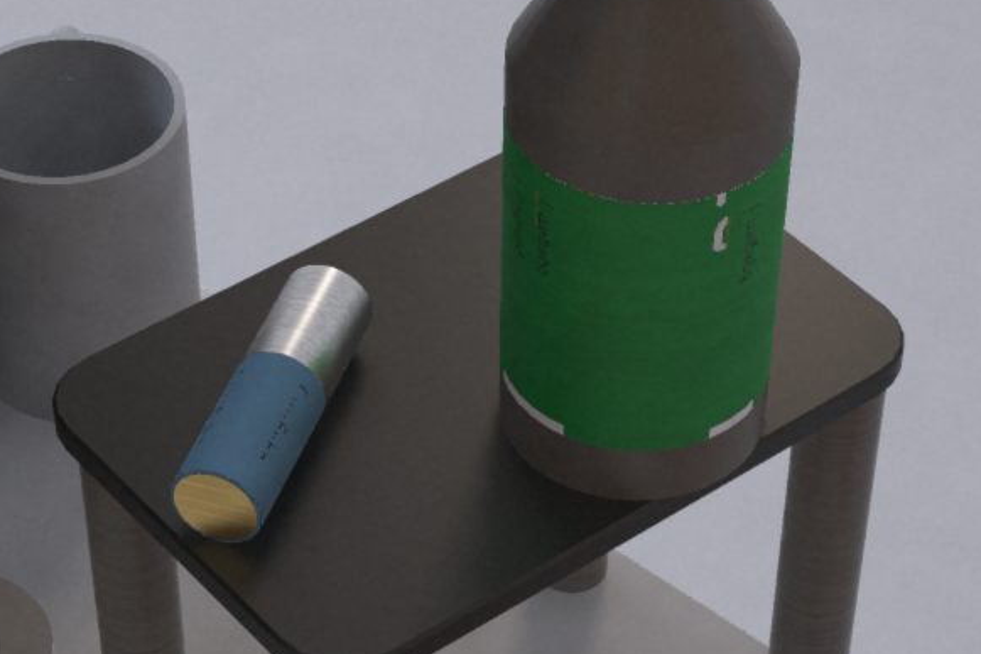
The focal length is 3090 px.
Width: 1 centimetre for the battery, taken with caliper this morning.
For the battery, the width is 1 centimetre.
